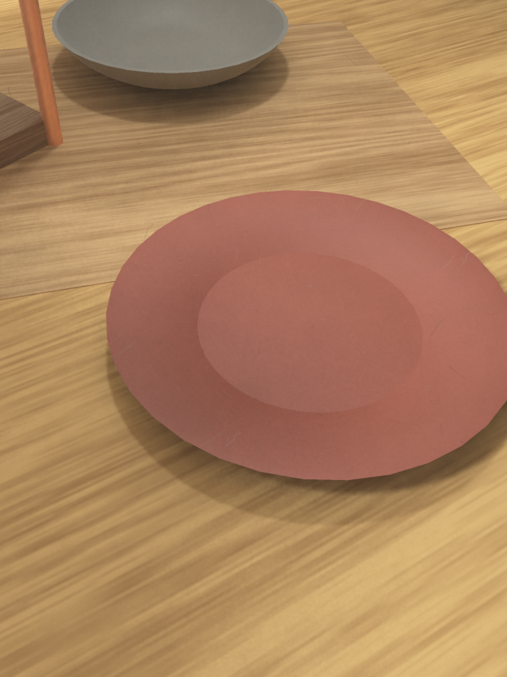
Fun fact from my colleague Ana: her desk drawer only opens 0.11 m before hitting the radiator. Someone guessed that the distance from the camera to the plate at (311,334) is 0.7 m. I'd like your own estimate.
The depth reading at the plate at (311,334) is 0.312 m.
